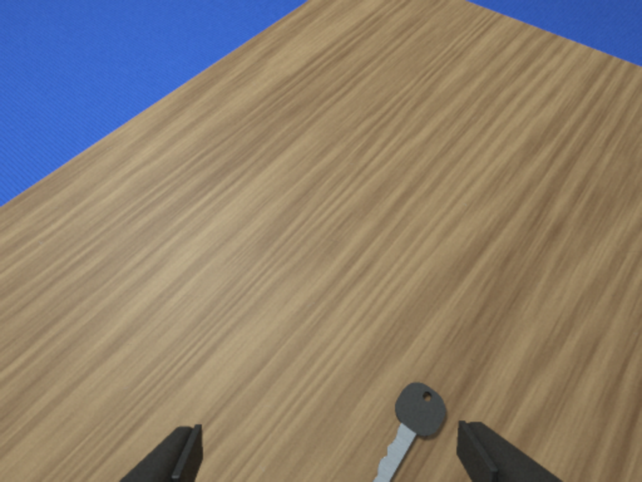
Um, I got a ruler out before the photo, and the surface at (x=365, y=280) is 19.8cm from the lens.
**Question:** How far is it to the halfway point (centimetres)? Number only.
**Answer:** 9.9

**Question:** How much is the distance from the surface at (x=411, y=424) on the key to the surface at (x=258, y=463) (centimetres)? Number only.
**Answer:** 6.5

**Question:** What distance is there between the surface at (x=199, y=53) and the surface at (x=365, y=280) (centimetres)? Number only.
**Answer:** 171

